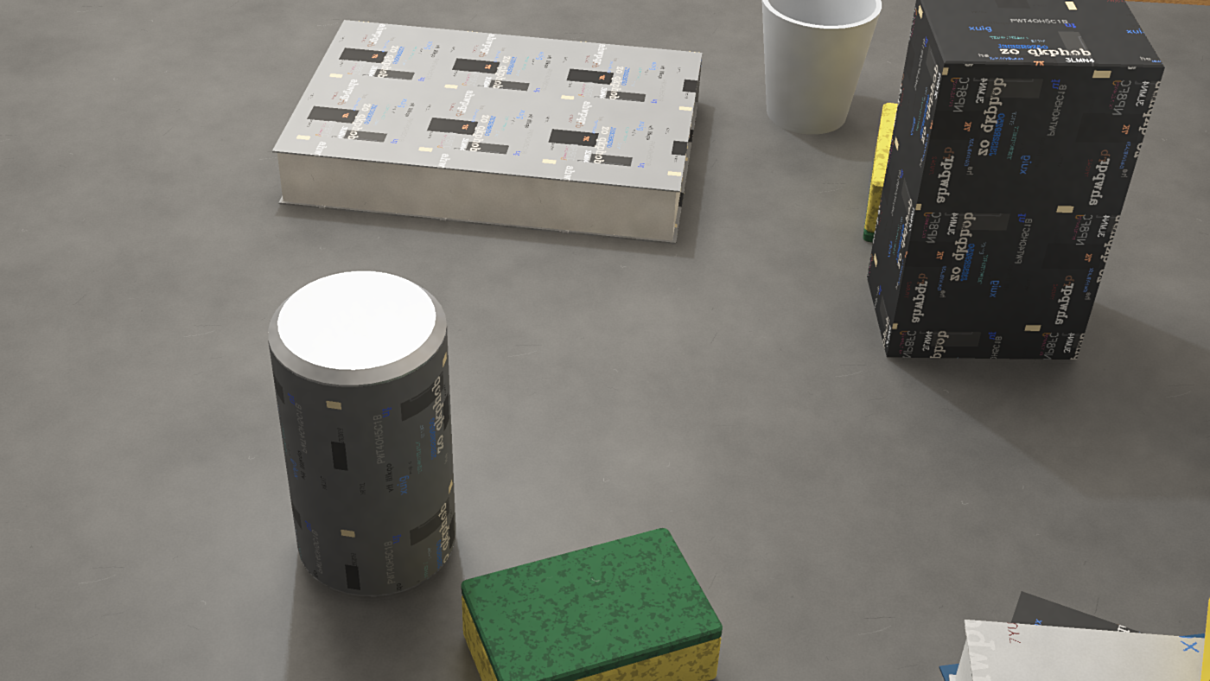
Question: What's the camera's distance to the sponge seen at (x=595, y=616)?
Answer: Depth: 577 millimetres.

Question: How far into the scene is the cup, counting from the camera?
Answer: 867 millimetres.

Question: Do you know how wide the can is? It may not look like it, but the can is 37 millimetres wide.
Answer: 37 millimetres wide.

